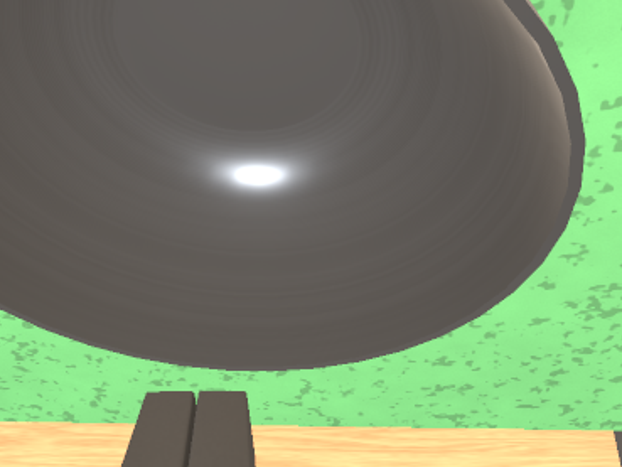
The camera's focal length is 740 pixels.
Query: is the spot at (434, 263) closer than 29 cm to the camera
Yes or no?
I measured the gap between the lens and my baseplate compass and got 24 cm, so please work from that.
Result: Yes.
